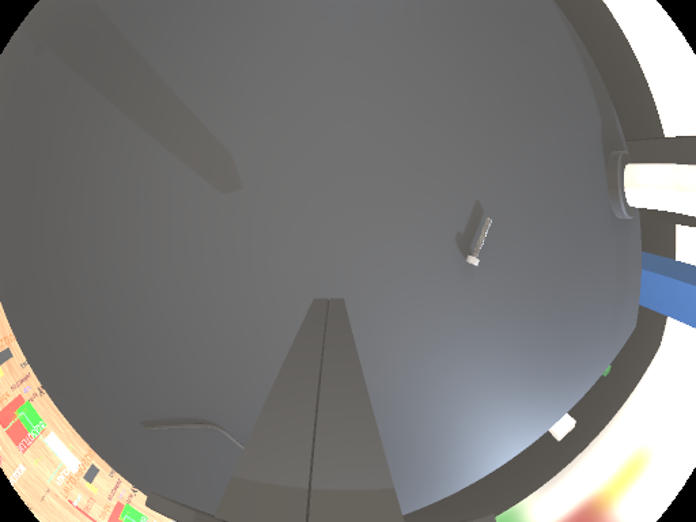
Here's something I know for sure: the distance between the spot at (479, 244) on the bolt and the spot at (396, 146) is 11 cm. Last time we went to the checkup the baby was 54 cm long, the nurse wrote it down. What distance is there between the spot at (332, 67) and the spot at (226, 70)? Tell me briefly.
9 cm
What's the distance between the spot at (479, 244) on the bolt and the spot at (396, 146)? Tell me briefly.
It comes to 11 cm.
